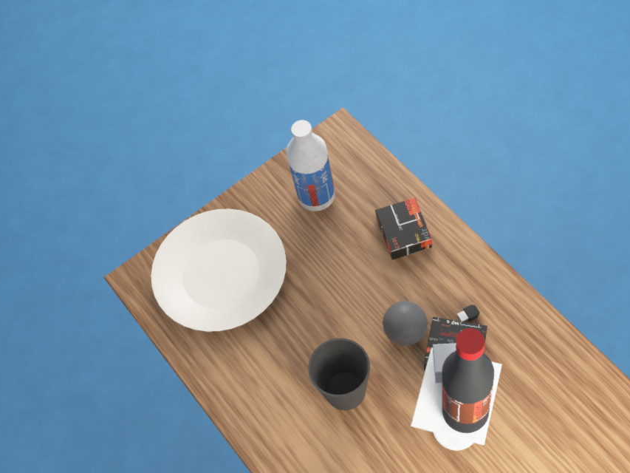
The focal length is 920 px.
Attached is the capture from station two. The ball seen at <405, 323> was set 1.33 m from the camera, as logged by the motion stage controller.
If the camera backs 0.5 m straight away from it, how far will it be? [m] 1.83
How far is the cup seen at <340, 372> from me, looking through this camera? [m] 1.37
